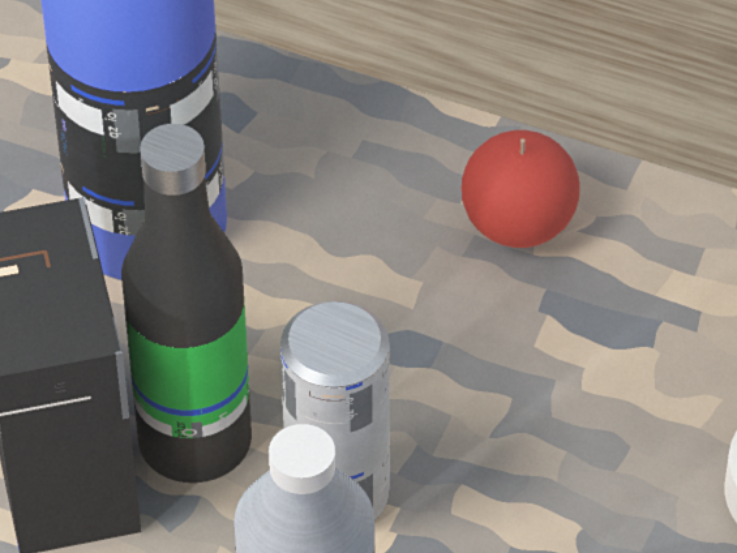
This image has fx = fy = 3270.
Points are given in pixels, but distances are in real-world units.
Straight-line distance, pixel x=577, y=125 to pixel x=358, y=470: 1.35m.
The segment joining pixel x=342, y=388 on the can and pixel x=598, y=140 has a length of 1.39m.
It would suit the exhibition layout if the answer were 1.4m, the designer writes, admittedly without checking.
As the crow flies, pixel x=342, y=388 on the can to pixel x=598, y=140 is 1.39m.
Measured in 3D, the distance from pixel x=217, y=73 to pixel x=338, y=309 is 0.18m.
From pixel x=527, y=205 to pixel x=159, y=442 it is 0.24m.
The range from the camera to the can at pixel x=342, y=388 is 1.58m.
